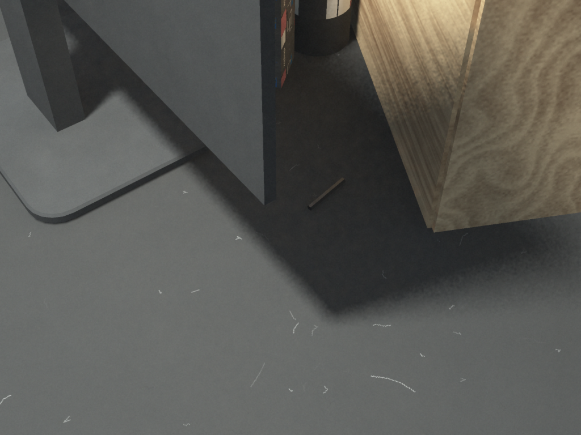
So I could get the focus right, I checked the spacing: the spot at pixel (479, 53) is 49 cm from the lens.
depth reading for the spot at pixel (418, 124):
60.7 cm.
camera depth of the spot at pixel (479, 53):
49 cm.
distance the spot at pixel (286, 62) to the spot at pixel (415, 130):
15.8 cm.
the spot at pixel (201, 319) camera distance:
56.5 cm.
